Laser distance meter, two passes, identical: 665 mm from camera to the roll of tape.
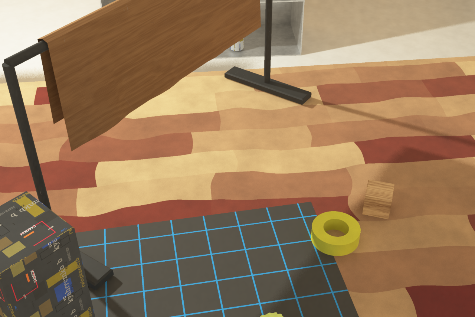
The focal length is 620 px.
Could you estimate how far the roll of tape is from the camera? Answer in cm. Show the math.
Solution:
Depth ≈ 66.5 cm (your figure)
No estimate is needed, so the answer is 66.5 cm.
